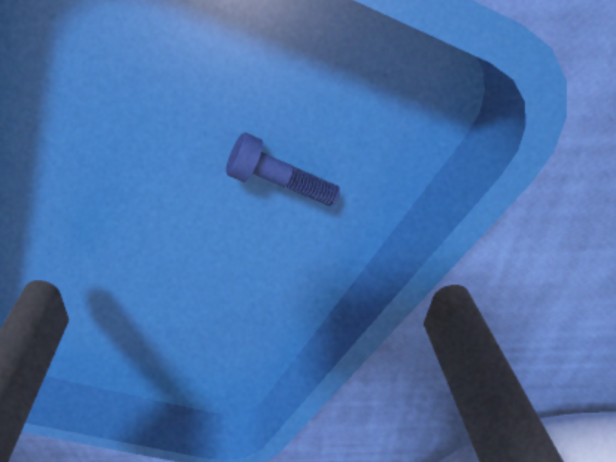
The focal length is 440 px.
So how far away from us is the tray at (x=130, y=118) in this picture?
10.1 centimeters.
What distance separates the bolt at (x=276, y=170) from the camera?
10.5 centimeters.
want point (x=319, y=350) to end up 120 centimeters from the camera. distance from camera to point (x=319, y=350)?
15.1 centimeters.
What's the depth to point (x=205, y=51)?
9.3 centimeters.
